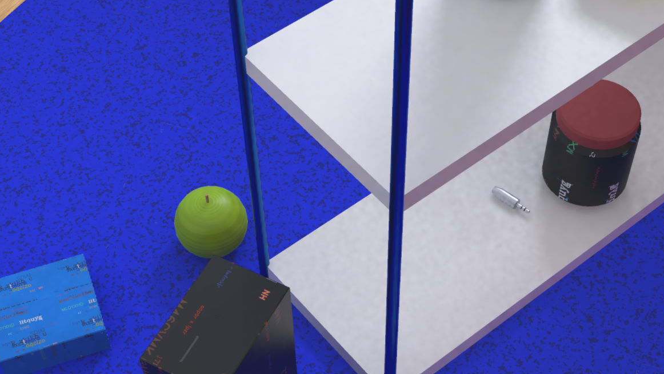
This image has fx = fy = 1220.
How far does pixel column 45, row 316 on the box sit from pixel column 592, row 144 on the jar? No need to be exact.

0.48 m or so.

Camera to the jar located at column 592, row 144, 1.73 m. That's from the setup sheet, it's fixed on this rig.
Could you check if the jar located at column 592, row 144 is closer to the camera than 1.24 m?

No.

